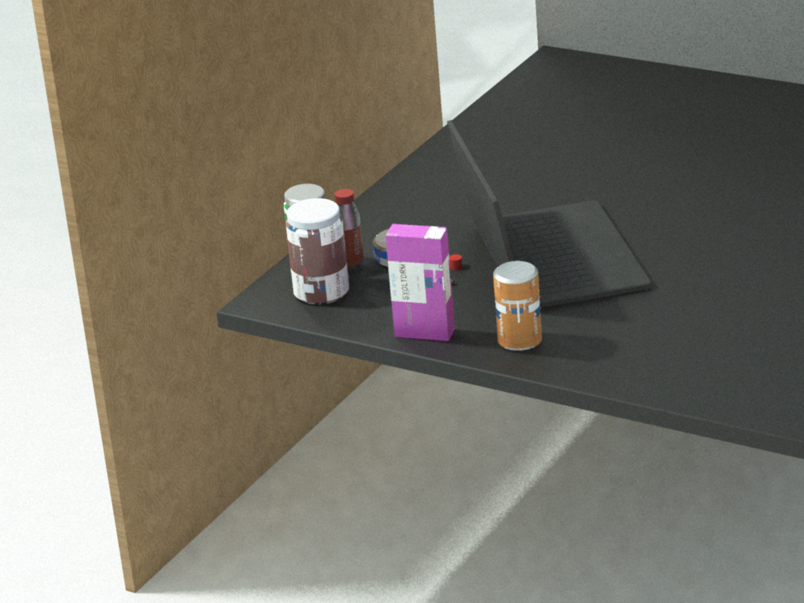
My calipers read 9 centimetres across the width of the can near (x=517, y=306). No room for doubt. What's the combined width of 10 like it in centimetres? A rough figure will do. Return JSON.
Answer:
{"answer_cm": 90}
